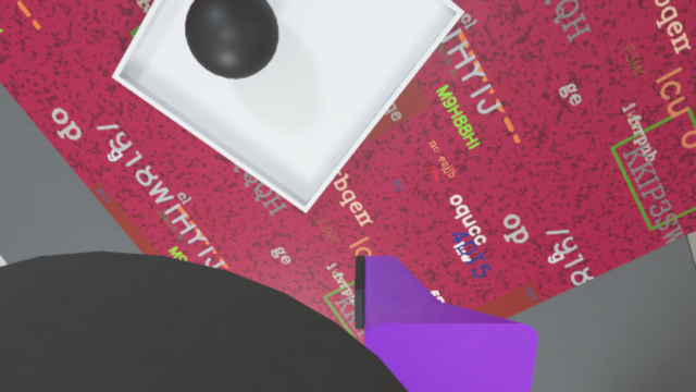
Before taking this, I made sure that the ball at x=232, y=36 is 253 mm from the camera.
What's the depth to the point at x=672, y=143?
308 mm.
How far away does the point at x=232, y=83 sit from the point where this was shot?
309 mm.
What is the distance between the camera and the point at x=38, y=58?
313 mm.
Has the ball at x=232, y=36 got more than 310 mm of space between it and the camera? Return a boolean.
False
